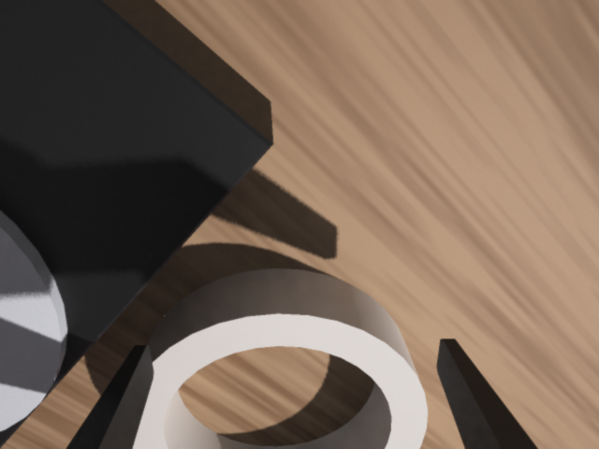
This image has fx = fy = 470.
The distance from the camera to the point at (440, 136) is 0.139m.
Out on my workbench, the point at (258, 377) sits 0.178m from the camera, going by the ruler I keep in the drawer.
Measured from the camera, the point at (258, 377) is 0.178m away.
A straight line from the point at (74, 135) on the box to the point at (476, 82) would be 0.104m long.
